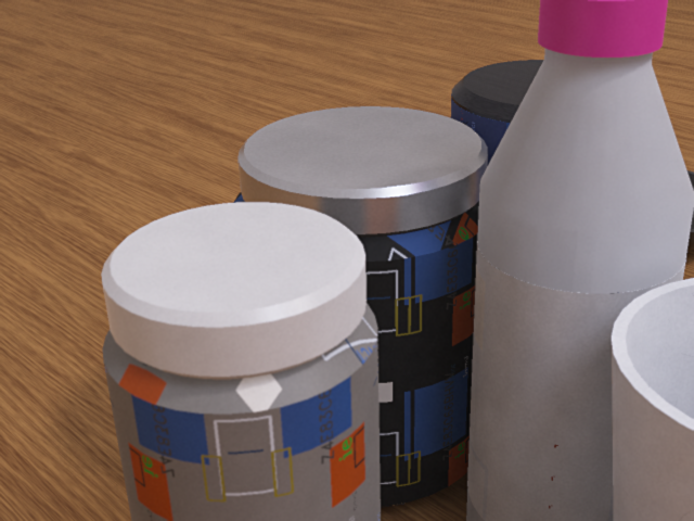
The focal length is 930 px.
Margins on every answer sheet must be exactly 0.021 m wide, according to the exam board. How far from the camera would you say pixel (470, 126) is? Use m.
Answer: 0.313
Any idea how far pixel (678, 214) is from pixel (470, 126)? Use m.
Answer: 0.1
